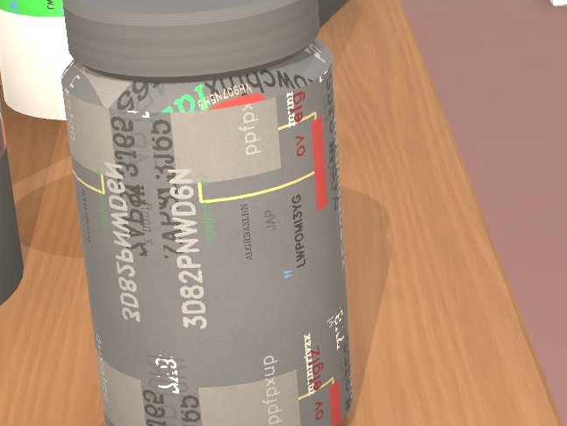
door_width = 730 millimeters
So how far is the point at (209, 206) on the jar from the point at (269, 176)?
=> 14 millimeters
